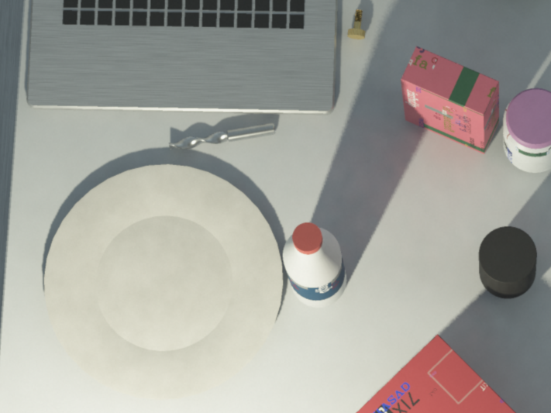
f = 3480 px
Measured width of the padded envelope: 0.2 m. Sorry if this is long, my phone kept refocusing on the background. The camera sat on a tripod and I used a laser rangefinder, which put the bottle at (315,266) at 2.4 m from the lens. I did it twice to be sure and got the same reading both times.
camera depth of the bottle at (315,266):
2.4 m.
